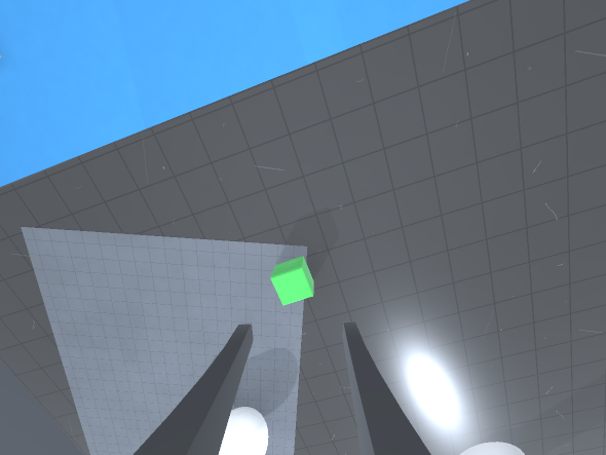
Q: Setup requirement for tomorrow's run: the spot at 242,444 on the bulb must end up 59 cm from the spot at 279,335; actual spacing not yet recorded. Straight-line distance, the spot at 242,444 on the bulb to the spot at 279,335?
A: 10.2 cm.
